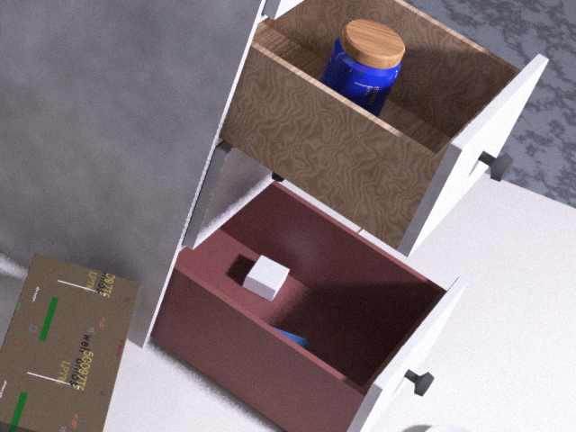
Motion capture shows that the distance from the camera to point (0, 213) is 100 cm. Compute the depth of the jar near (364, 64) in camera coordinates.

About 84.8 cm.

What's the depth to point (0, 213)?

100 cm.

